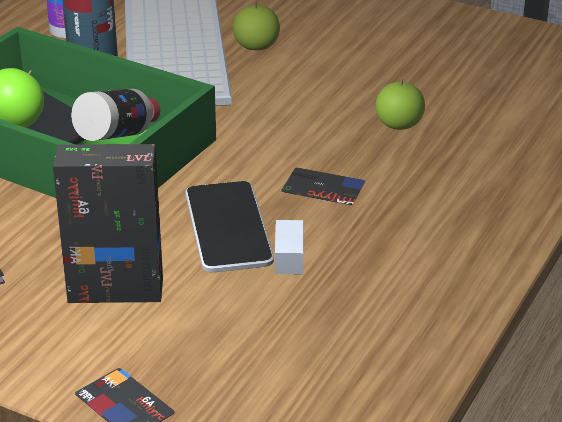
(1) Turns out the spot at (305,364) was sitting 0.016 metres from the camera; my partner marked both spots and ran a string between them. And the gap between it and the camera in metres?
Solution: Roughly 1.34 metres. The 0.016 metres figure must have the wrong number or unit.
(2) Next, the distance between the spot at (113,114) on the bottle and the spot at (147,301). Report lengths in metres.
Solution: Looks like 0.25 metres.
